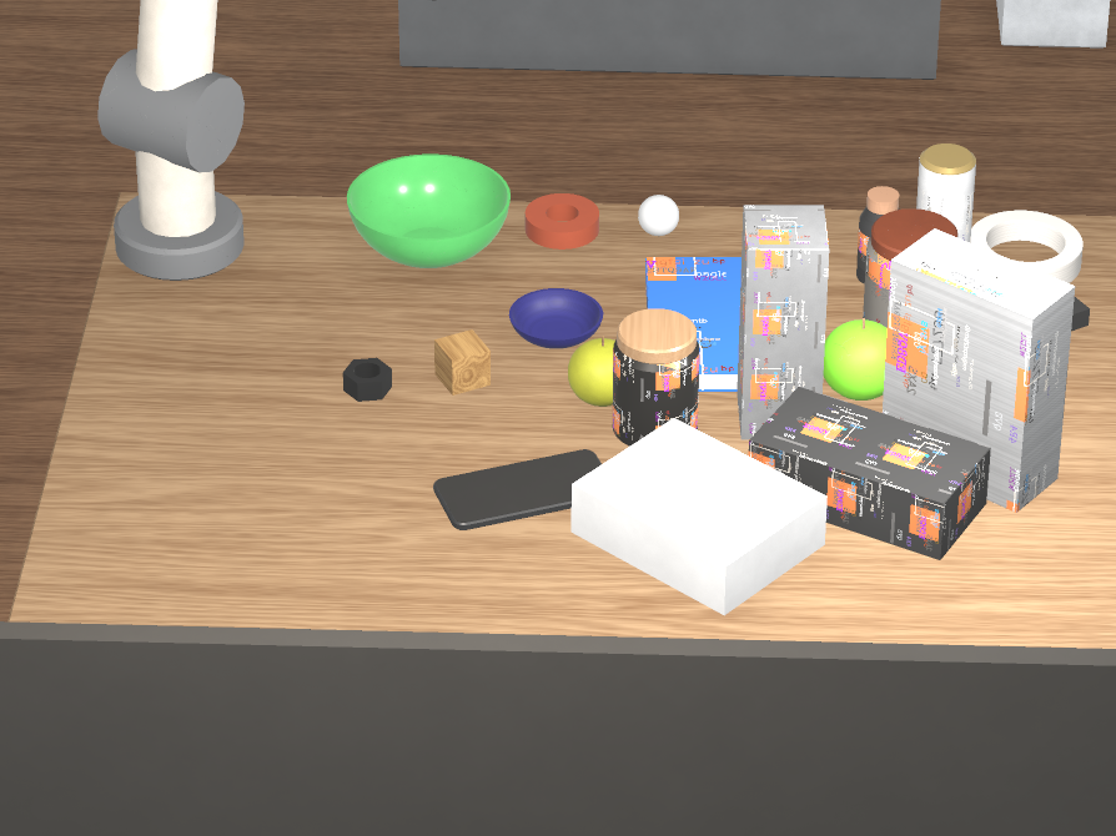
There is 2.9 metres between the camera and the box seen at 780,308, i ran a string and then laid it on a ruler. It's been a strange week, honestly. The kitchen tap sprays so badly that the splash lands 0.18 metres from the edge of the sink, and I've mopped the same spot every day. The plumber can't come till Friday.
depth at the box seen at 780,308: 2.9 metres
